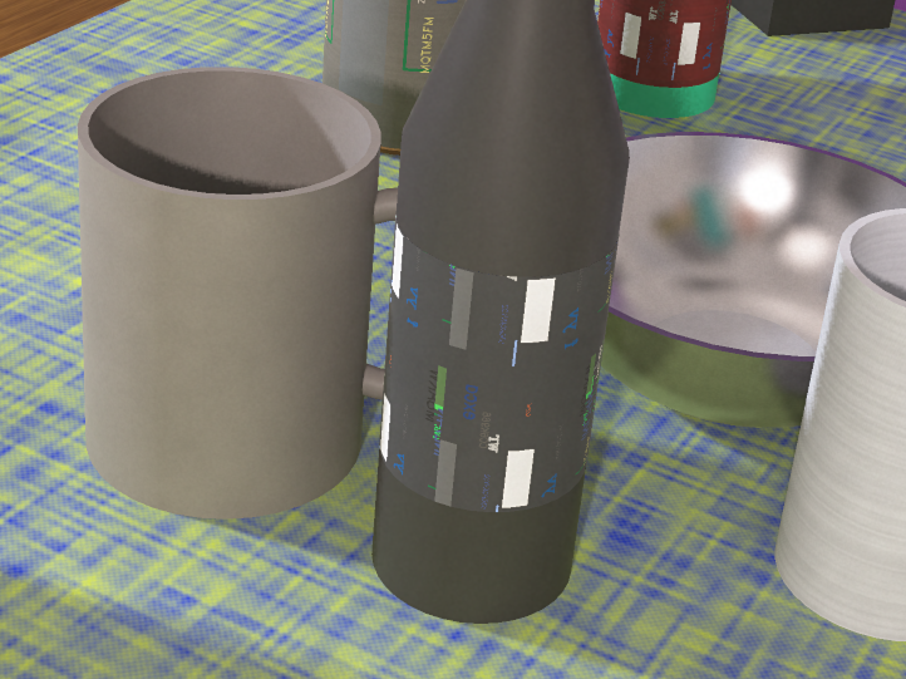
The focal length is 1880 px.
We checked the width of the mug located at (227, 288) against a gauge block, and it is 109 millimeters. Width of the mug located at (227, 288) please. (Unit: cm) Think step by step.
Real size = 10.9 cm (as stated)
So the width is 10.9 cm.
